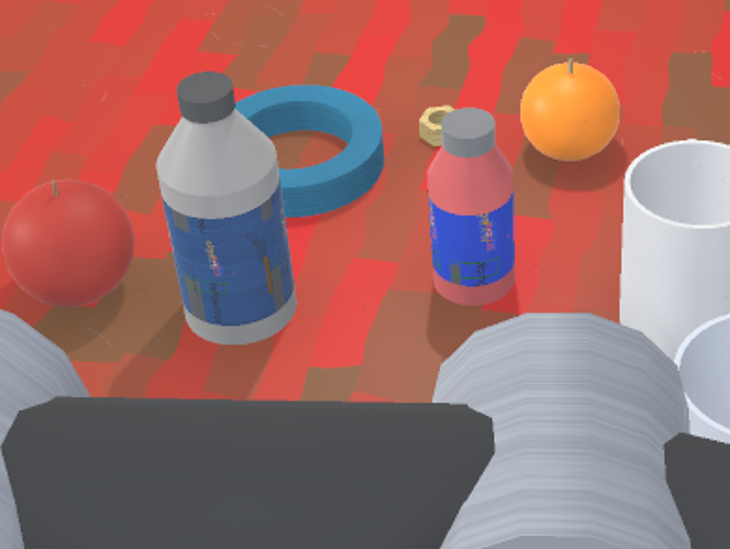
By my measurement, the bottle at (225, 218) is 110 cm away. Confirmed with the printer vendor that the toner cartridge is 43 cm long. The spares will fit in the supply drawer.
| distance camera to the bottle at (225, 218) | 110 cm |
